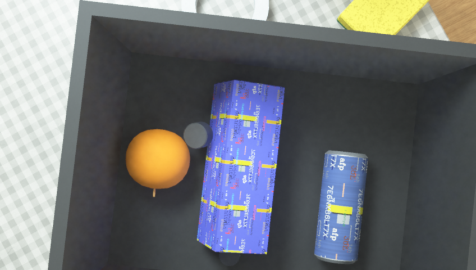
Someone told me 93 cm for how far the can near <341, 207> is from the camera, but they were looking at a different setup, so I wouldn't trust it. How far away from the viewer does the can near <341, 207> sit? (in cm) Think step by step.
True size: about 5.2 cm
Endpoints: (319, 205), (362, 209)
Size in the image = sqrt((362 - 319)^2 + (209 - 205)^2) = 43 px
Focal length: about 610 px
Distance = focal length * true size / size in the image = 610 * 5.2 / 43 = 73.8 cm
